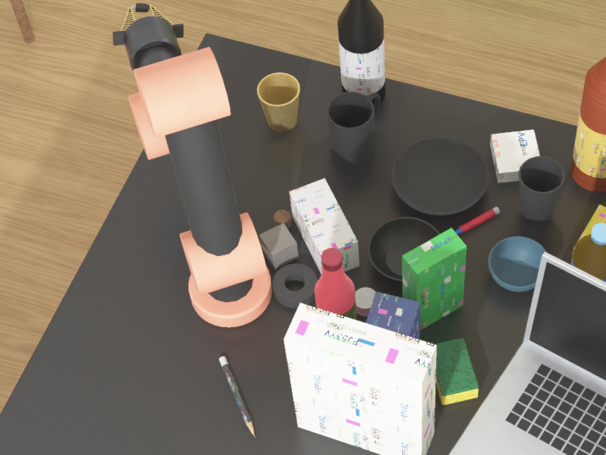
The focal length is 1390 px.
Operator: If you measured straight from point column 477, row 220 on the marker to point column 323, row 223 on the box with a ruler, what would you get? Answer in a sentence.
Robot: As the crow flies, point column 477, row 220 on the marker to point column 323, row 223 on the box is 0.9 feet.
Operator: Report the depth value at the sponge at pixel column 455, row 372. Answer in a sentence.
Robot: The z-distance from the camera to the sponge at pixel column 455, row 372 is 6.8 feet.
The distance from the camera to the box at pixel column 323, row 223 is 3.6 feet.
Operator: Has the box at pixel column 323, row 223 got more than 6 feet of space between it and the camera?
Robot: No
